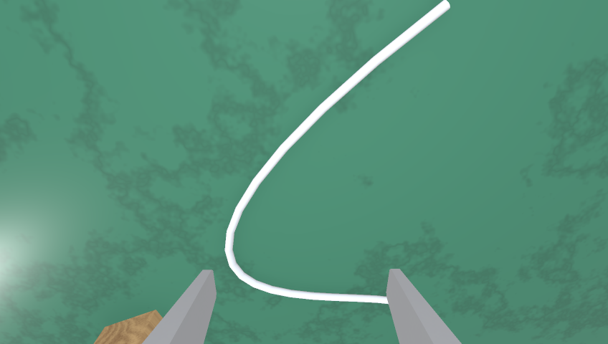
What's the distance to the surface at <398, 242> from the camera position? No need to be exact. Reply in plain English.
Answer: The distance from the camera to the surface at <398, 242> is 0.19m.
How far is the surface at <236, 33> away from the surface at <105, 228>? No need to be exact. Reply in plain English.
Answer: The 3D distance between the surface at <236, 33> and the surface at <105, 228> comes to 0.14m.
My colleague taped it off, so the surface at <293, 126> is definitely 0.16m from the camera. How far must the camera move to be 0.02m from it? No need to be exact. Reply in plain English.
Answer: Going by the figure you gave, it's 0.14m.
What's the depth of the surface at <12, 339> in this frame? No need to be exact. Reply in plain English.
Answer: The surface at <12, 339> is at a depth of 0.21m.
